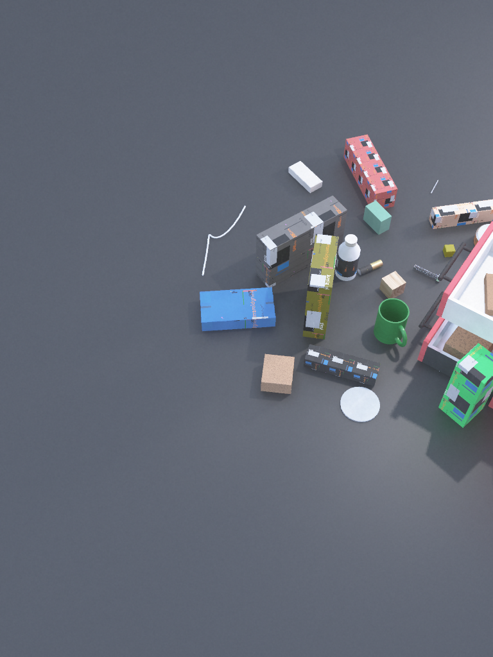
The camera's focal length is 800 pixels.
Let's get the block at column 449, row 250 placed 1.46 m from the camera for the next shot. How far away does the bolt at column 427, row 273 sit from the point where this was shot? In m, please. About 2.03 m.
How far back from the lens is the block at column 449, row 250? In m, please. About 2.05 m.
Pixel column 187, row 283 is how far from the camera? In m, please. About 2.03 m.
